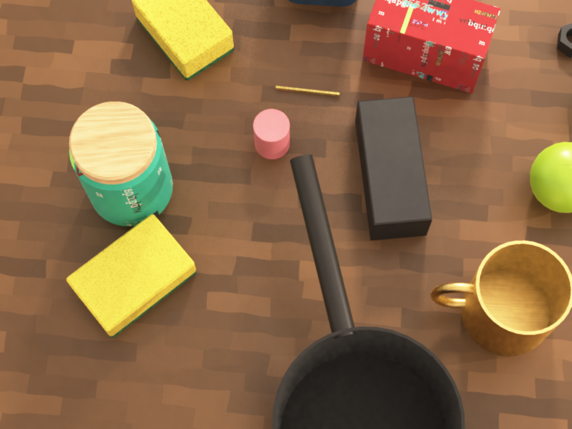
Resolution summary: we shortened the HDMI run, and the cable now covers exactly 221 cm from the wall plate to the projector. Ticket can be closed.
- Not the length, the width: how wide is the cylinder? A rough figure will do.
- ~4 cm
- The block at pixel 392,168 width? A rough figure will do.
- ~6 cm
